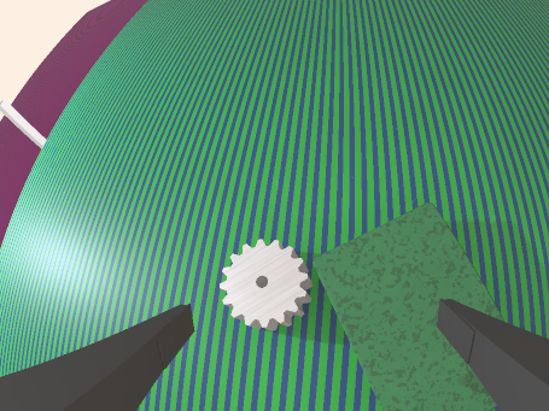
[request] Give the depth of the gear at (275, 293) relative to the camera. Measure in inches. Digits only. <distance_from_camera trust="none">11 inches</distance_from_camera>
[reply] 6
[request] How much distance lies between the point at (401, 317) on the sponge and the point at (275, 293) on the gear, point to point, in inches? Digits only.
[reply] 3
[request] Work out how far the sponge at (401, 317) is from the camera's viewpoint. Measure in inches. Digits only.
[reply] 5
